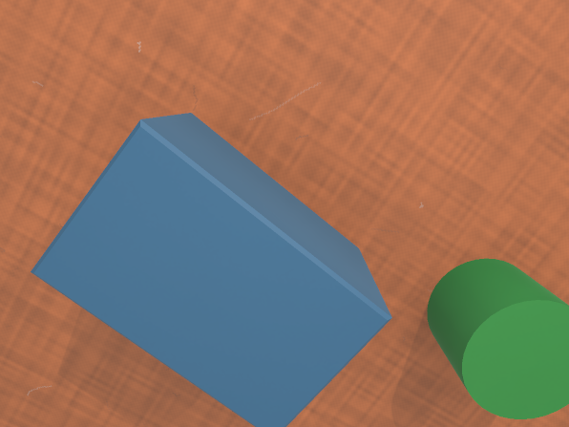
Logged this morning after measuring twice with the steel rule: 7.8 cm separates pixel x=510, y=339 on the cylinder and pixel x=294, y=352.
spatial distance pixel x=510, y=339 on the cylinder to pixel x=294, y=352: 7.8 cm.
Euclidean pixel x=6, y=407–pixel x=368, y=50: 22.3 cm.
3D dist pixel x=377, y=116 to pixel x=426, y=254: 6.1 cm.
